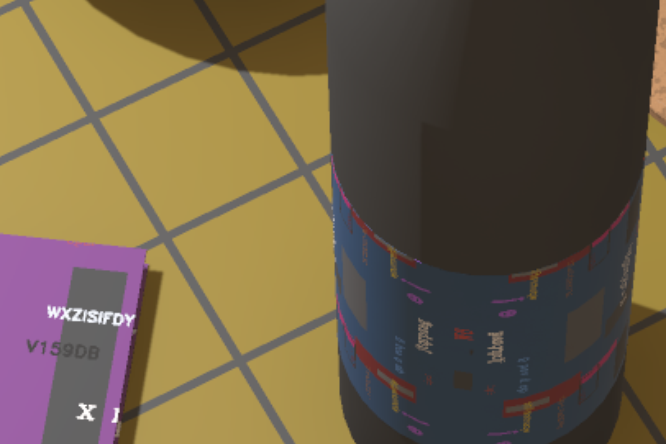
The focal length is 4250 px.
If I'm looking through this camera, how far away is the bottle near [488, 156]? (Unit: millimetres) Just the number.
1104
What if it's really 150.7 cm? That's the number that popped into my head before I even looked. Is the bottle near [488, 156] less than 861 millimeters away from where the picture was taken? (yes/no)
No
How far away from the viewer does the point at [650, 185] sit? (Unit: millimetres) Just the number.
1352
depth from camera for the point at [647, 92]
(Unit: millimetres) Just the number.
1134
